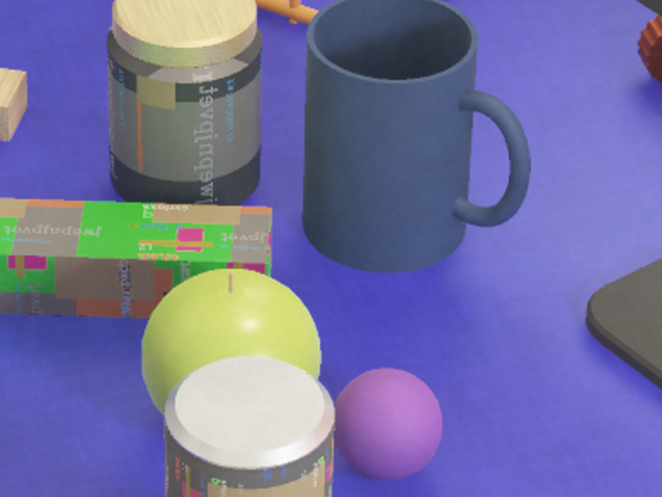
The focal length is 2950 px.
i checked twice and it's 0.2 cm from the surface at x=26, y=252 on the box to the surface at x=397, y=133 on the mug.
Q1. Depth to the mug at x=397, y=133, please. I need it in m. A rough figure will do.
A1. approximately 1.4 metres

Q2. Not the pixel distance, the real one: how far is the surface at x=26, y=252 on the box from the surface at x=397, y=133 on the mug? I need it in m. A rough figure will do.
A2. It looks closer to 0.2 metres, so I'd double-check that 0.2 cm.

